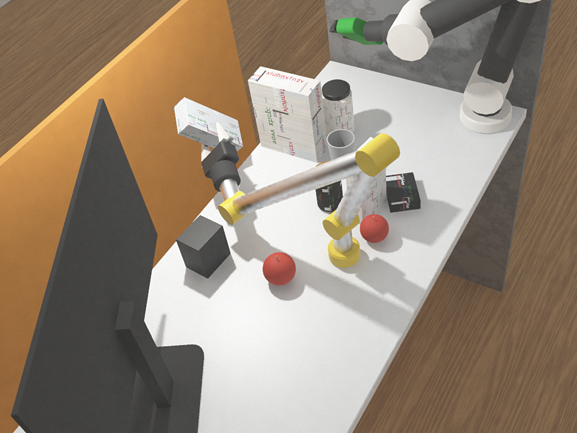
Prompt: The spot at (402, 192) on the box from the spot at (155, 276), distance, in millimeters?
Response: 588 mm

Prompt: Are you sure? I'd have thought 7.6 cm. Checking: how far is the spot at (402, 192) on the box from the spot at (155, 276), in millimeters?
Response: 588 mm

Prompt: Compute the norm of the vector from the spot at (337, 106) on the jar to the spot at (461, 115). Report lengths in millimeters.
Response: 319 mm

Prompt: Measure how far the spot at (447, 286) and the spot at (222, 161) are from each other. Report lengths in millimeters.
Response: 1150 mm

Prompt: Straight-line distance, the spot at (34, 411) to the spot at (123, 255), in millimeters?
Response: 414 mm

